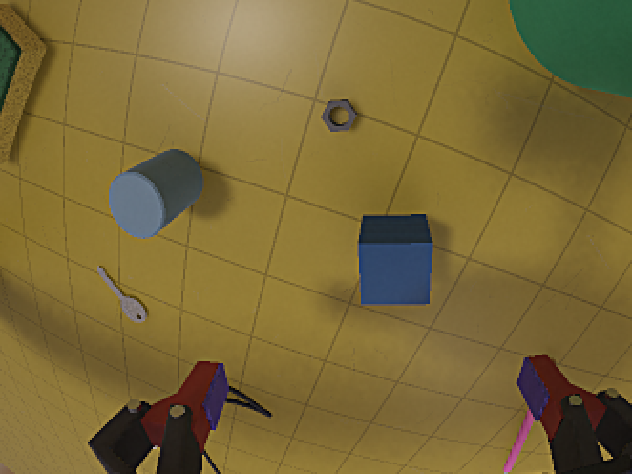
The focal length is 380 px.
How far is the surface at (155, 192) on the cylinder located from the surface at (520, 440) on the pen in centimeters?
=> 28.3 centimeters
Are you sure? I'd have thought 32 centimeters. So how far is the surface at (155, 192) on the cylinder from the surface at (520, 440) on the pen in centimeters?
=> 28.3 centimeters
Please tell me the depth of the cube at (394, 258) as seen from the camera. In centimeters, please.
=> 15.2 centimeters
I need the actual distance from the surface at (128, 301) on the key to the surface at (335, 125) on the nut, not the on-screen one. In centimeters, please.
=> 17.3 centimeters
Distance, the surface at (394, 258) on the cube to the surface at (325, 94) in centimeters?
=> 7.6 centimeters
